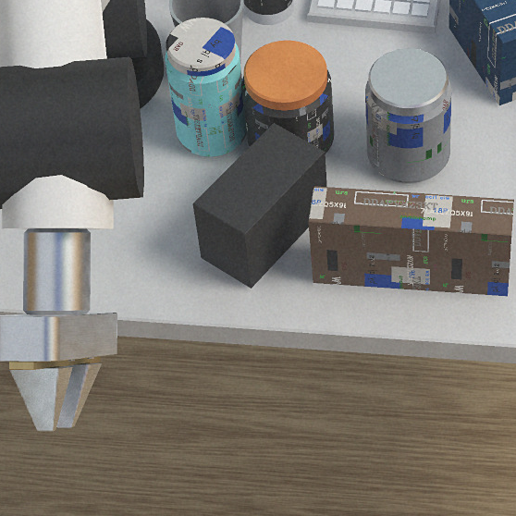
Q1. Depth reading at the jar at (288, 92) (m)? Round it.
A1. 1.7 metres

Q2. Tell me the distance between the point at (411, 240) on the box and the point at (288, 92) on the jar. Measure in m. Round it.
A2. 0.2 metres

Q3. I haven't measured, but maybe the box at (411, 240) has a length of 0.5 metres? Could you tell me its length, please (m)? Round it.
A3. 0.2 metres

